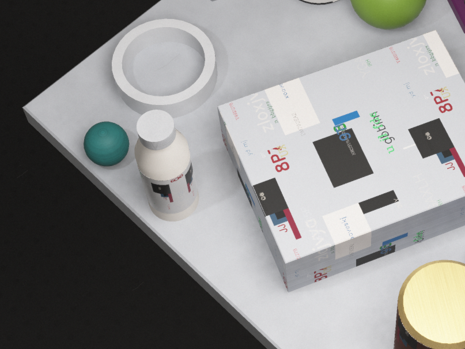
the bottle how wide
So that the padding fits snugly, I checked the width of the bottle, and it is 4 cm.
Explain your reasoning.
Actual span ~ 4.0 cm (your figure)
There's nothing to calculate: the width is 4.0 cm.
